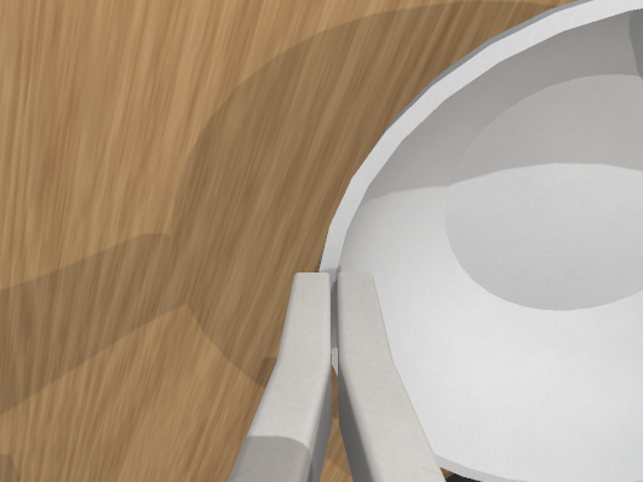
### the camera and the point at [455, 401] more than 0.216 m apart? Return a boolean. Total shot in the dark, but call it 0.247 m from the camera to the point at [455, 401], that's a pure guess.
false

